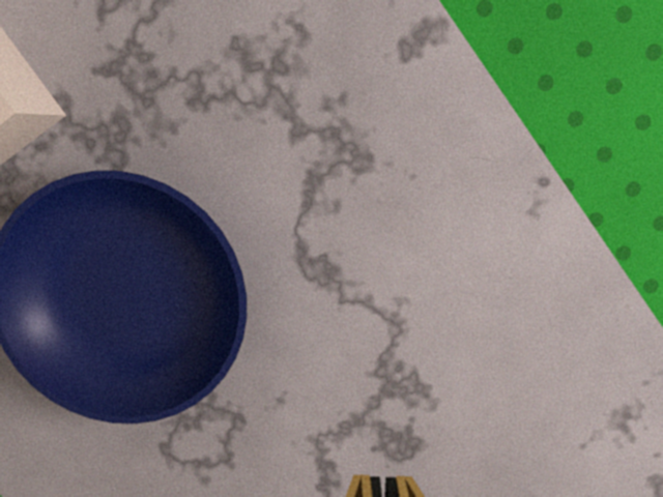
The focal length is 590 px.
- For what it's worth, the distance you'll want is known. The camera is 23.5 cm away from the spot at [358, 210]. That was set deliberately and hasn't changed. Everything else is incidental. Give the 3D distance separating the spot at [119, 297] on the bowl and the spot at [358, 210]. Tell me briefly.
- 10.4 cm
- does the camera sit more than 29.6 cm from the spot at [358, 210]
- No.
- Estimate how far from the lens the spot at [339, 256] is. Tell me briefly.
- The camera is 23.9 cm from the spot at [339, 256].
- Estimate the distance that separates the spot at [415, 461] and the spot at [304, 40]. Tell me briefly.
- 18 cm
